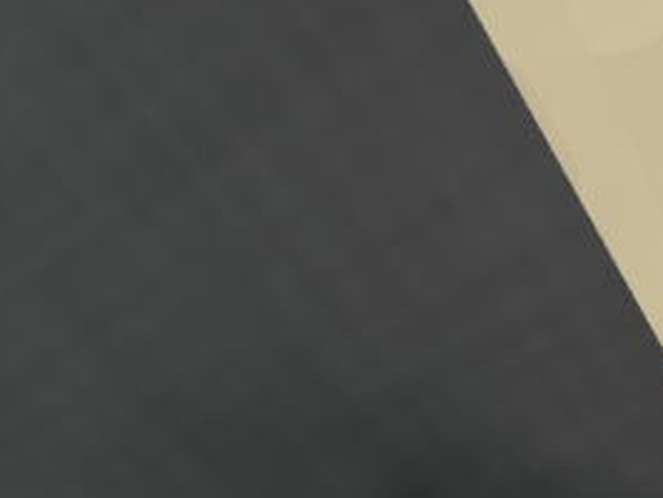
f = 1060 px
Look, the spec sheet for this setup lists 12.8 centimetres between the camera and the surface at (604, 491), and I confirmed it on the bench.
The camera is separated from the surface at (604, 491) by 12.8 centimetres.
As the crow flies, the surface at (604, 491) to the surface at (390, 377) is 3.1 centimetres.
